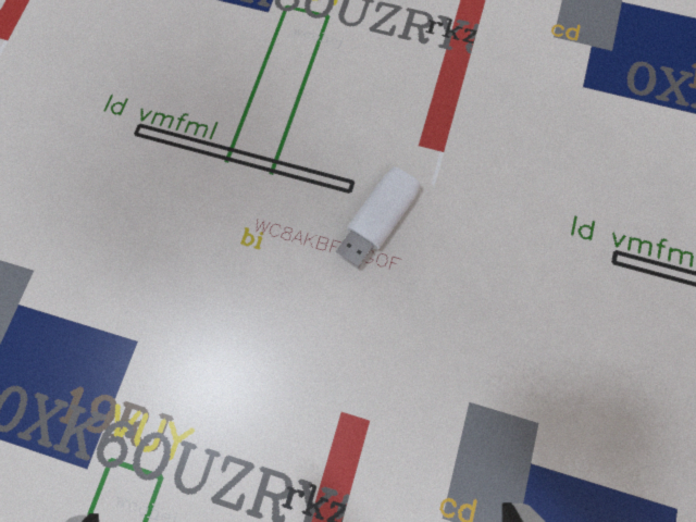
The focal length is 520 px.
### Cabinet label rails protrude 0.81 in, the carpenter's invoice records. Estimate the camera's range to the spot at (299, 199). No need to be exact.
9 in.

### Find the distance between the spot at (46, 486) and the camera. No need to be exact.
8 in.

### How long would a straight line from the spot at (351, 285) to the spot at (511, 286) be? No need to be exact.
3 in.

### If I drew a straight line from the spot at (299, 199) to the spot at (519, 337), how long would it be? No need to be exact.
4 in.

